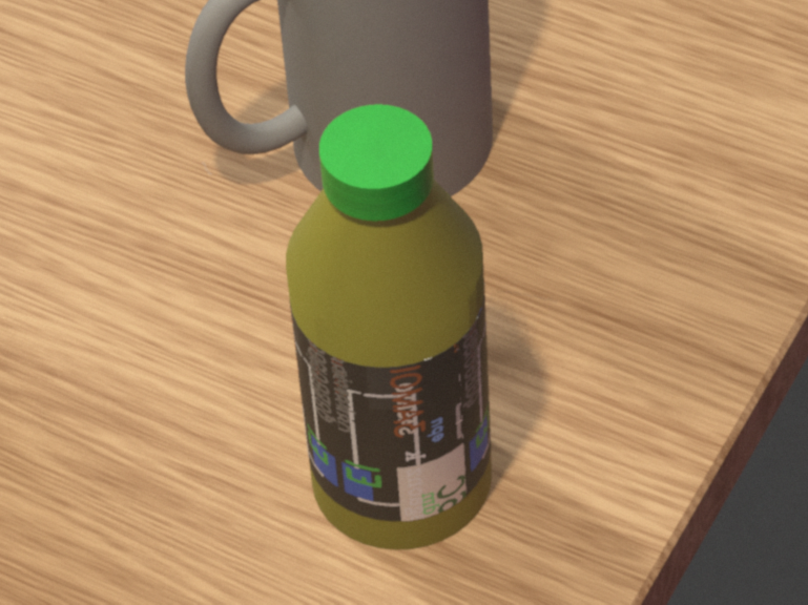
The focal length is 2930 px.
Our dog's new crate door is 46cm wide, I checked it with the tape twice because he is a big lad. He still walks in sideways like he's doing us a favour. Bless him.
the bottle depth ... 79cm
